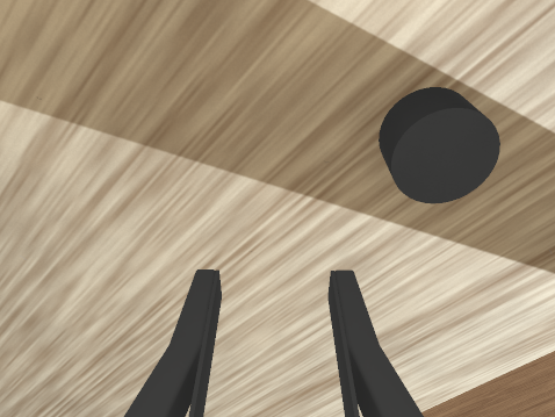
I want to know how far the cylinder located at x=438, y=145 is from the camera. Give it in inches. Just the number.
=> 6
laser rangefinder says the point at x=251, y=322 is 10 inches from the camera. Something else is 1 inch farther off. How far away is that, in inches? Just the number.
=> 11
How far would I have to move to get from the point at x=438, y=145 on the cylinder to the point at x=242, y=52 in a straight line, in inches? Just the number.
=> 3
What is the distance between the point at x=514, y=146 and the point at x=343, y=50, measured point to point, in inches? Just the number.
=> 4
